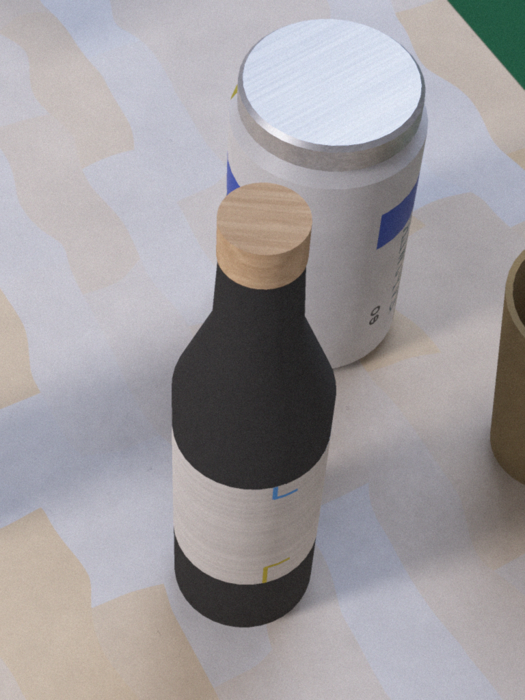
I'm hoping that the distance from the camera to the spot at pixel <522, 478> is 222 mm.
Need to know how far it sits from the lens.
~685 mm
